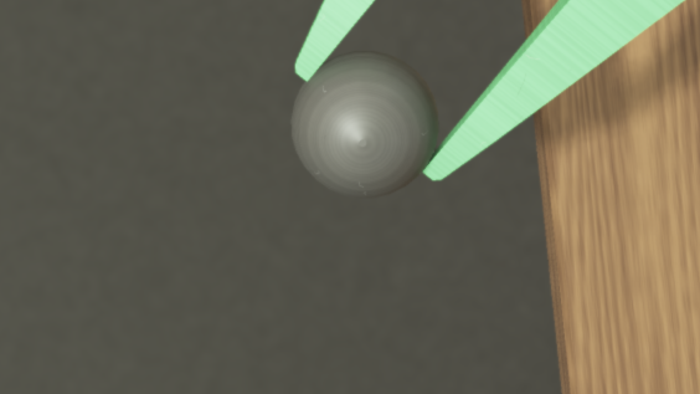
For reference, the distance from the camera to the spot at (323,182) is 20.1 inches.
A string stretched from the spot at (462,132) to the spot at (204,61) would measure 23.2 inches.
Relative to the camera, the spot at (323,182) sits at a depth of 20.1 inches.
